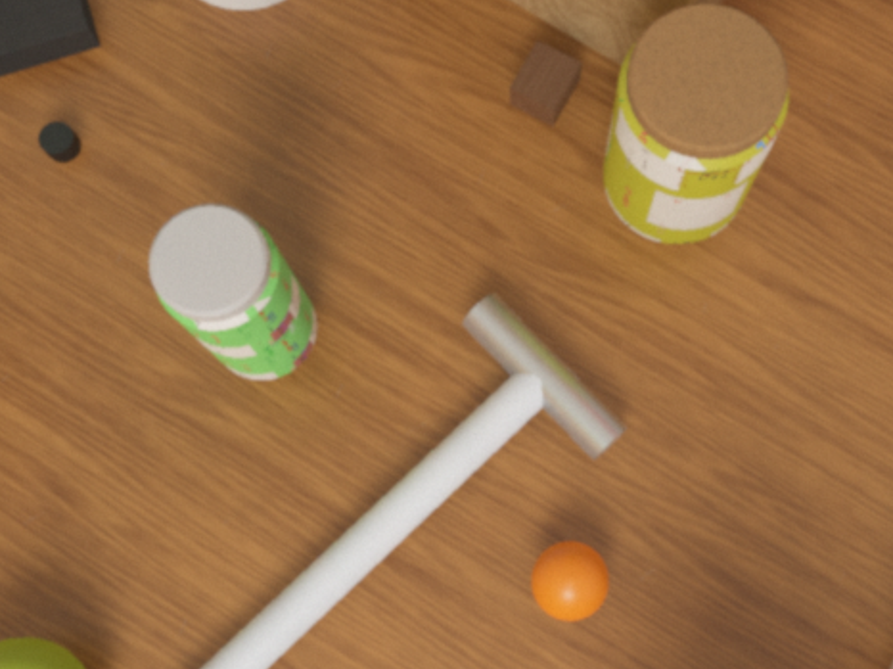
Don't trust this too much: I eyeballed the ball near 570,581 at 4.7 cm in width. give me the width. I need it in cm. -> 4.2 cm
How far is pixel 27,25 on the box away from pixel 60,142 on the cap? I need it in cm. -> 7.6 cm
